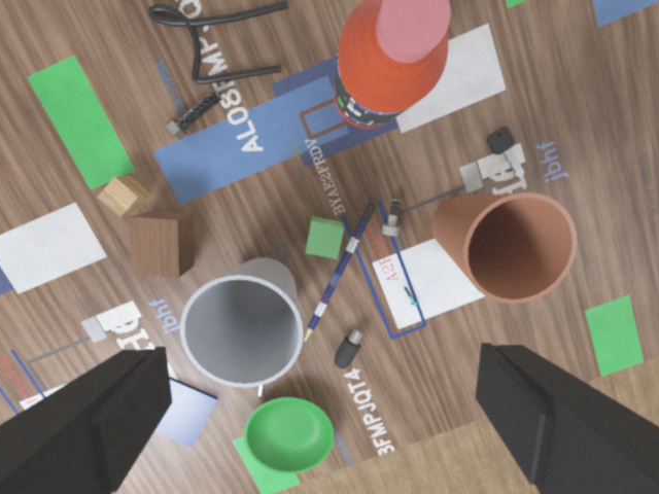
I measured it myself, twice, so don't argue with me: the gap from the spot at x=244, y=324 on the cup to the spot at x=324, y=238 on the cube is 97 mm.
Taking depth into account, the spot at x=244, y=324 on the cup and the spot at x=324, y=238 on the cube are 97 mm apart.
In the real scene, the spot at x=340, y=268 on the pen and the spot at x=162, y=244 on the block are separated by 138 mm, point to point.
